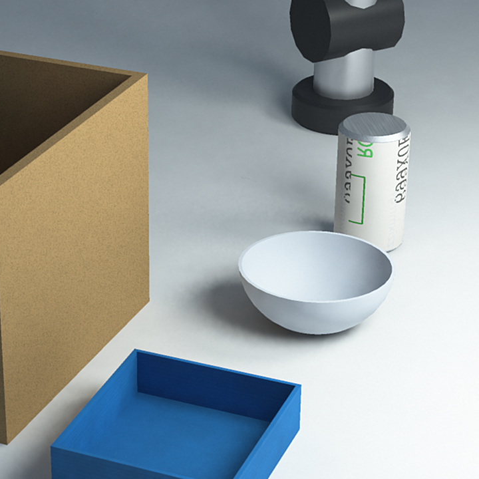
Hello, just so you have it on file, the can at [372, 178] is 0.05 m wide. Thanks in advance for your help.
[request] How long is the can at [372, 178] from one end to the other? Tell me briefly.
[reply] 0.09 m.
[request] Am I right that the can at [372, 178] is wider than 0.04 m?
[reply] yes
